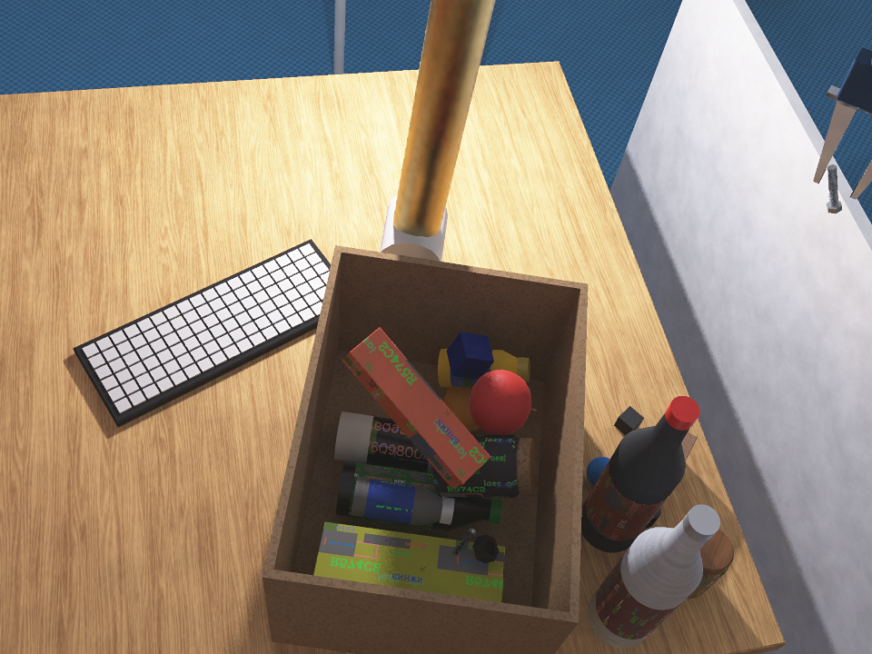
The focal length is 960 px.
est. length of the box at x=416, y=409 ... 18 cm
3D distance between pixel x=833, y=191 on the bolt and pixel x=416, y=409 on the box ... 53 cm
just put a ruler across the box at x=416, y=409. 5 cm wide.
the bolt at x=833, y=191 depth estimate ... 103 cm
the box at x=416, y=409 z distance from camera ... 97 cm
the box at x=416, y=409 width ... 5 cm
